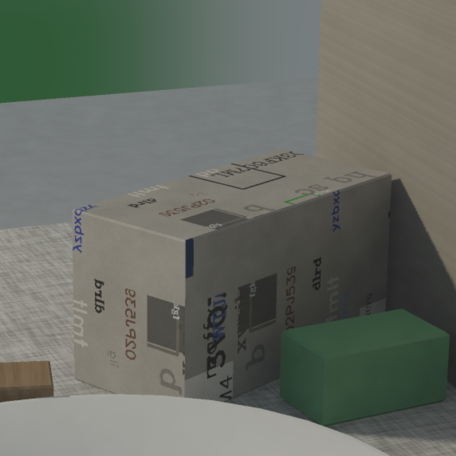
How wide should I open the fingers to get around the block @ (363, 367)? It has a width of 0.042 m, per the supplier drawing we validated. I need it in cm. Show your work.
True size = 4.2 cm (from the question)
So the width is 4.2 cm.
